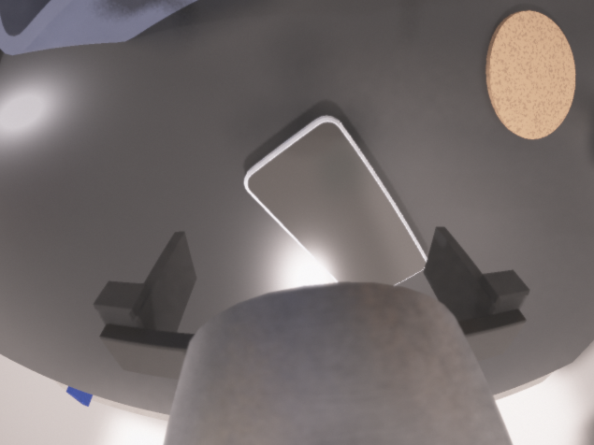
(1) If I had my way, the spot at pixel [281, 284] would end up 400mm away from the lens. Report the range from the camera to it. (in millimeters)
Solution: 222
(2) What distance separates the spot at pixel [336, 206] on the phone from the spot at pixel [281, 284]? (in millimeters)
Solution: 86
